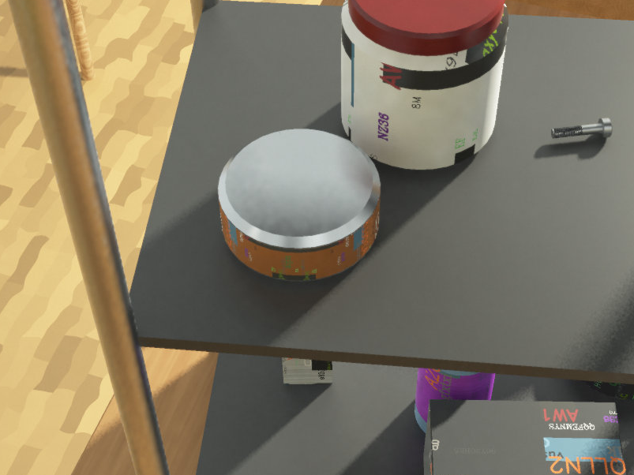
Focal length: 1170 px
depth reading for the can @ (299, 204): 60 cm
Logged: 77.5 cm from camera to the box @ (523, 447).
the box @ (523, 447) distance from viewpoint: 77.5 cm
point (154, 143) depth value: 241.6 cm
